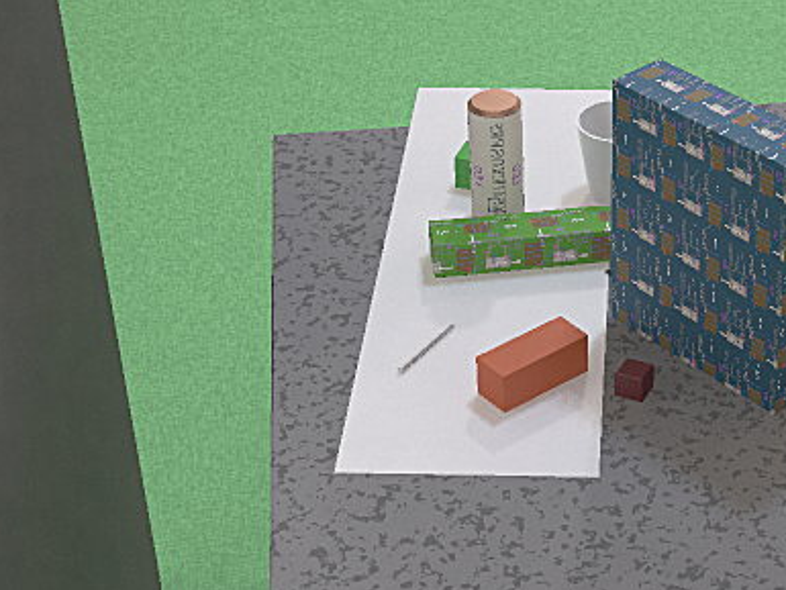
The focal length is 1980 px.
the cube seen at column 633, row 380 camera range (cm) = 175
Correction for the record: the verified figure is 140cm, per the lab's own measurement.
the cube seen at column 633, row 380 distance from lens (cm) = 140
